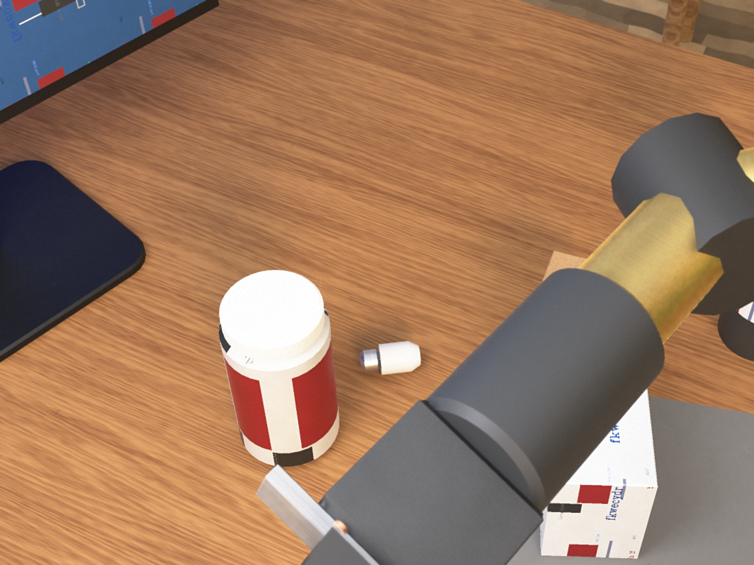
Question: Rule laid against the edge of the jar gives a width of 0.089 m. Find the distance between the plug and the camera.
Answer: 1.102 m

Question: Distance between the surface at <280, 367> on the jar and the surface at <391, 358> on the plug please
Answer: 0.186 m

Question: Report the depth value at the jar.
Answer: 0.936 m

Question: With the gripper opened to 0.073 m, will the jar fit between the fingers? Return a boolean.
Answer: False

